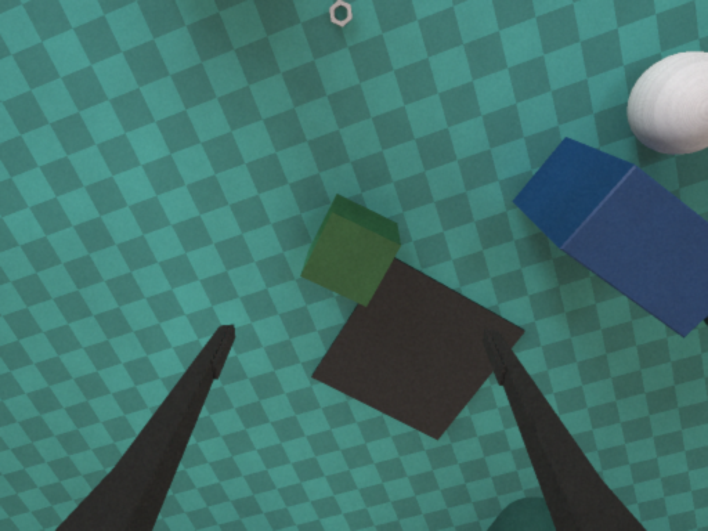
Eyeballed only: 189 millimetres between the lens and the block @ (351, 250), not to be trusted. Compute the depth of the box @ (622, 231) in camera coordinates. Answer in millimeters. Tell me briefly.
Somewhere near 200 millimetres.
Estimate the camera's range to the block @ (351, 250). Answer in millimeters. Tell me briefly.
About 247 millimetres.
